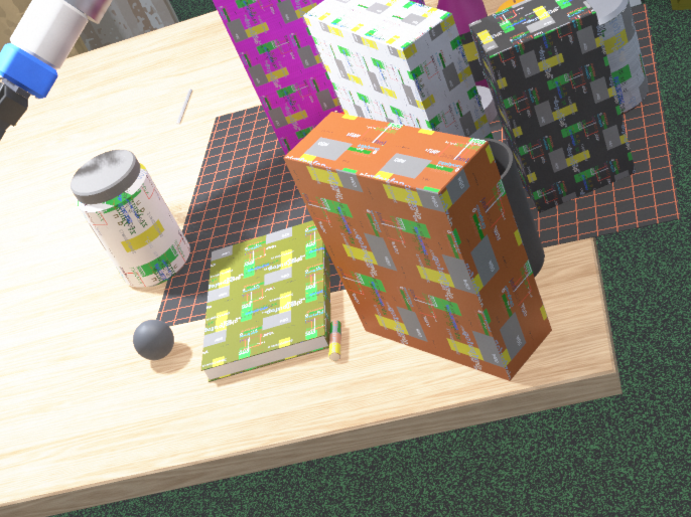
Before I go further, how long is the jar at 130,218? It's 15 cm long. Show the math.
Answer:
True span ≈ 15.0 cm, as given
There's nothing to calculate: the length is 15.0 cm.
